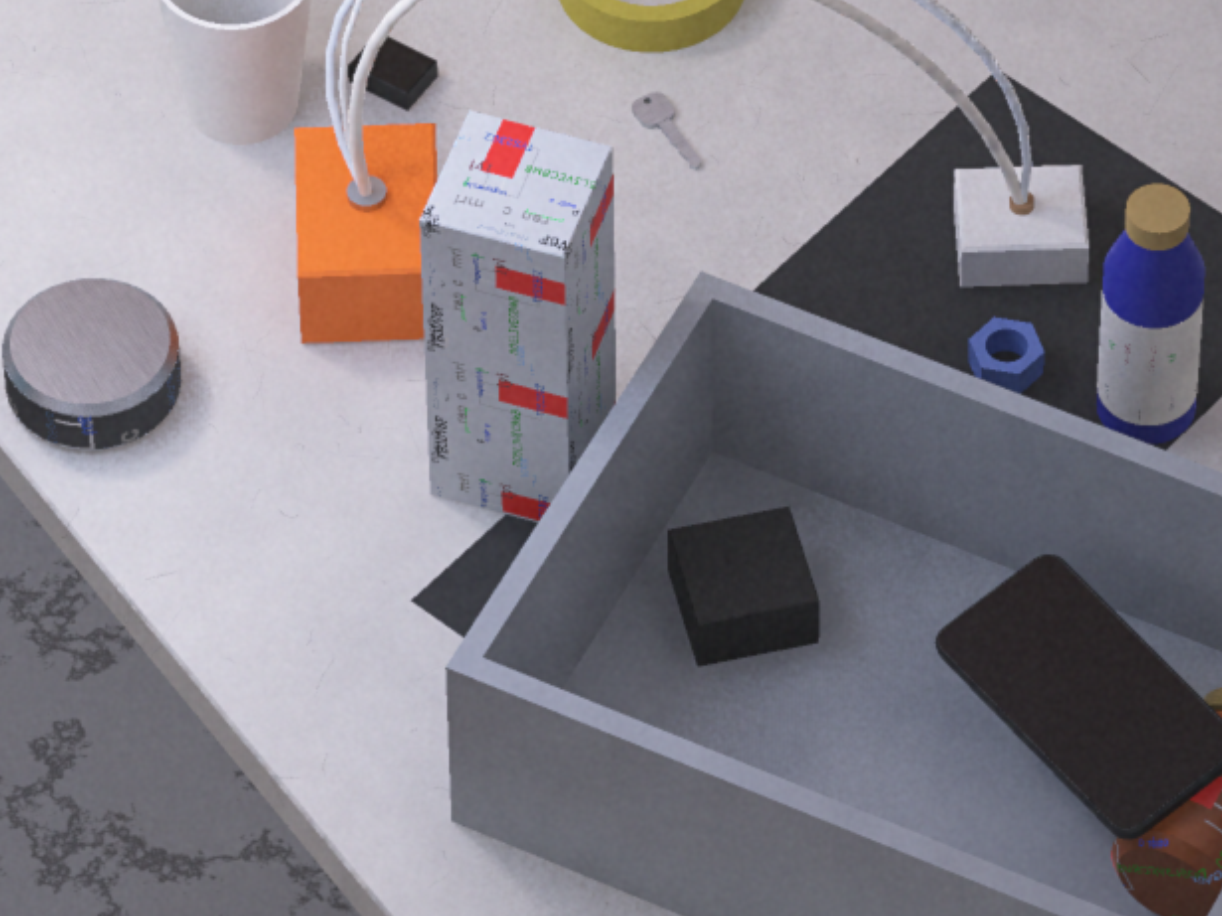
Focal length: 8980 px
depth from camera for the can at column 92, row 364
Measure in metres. Roughly 4.31 metres
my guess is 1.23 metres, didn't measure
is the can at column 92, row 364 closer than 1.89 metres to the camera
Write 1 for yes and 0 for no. 0
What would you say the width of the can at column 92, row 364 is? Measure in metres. Roughly 0.08 metres
